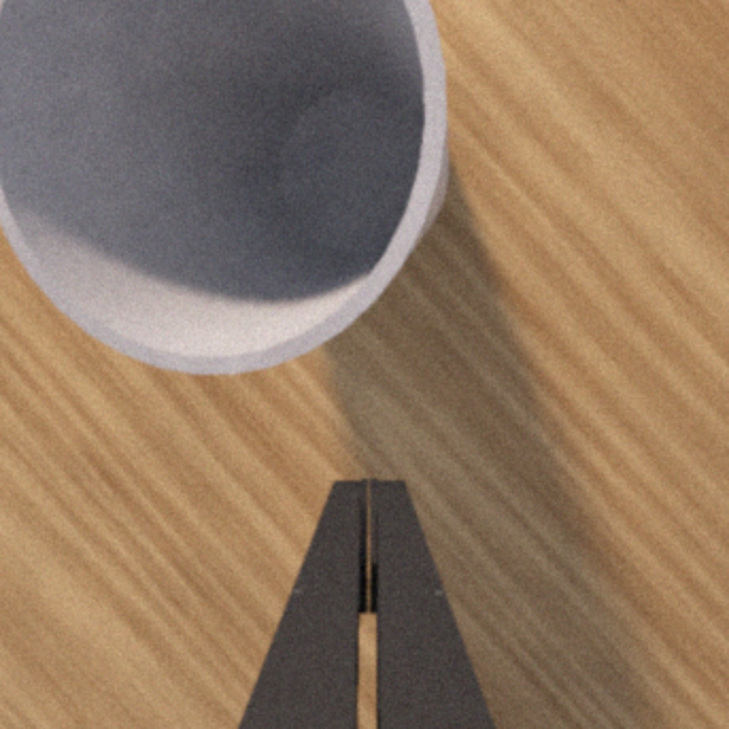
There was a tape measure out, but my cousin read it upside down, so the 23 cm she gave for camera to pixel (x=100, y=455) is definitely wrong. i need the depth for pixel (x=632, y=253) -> About 17.9 cm
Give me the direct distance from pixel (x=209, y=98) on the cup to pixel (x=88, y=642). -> About 23 cm
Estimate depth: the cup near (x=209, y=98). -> About 15 cm
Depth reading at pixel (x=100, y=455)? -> About 24.3 cm
